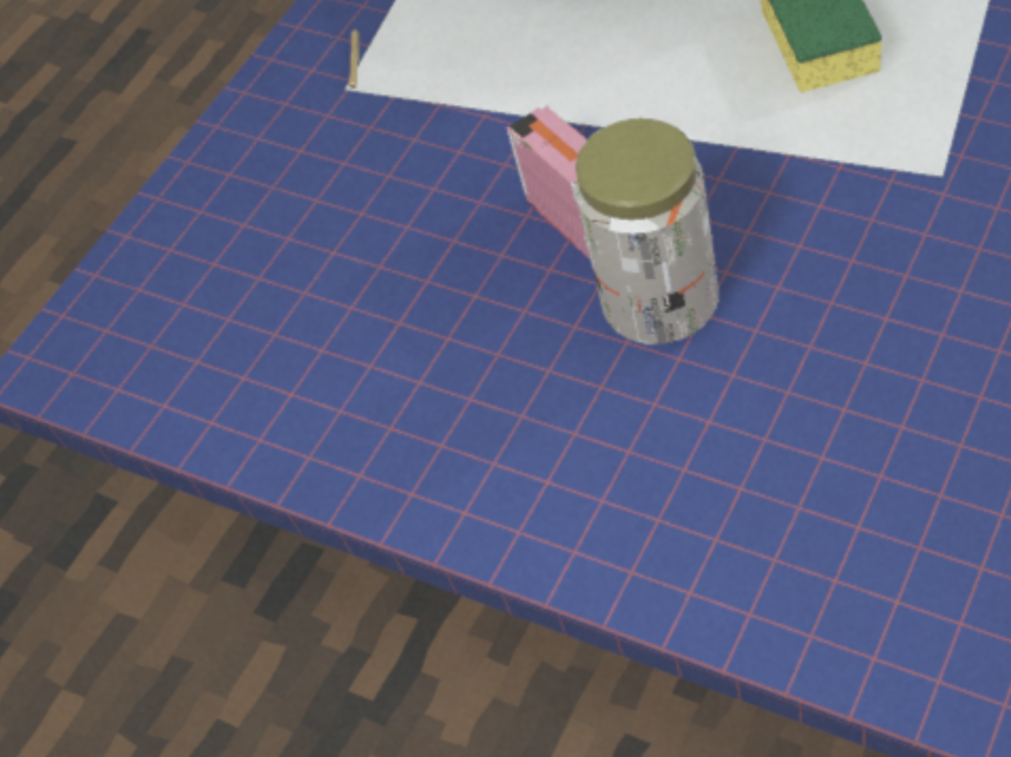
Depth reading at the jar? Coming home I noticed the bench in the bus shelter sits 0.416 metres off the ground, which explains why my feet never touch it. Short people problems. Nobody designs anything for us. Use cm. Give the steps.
Actual span: about 6.7 cm
Edges: (587, 242), (708, 218)
Apparent span = sqrt((708 - 587)^2 + (242 - 218)^2) = 123 px
Focal length: about 1540 px
Distance = focal length * actual span / apparent span = 1540 * 6.7 / 123 = 83.9 cm
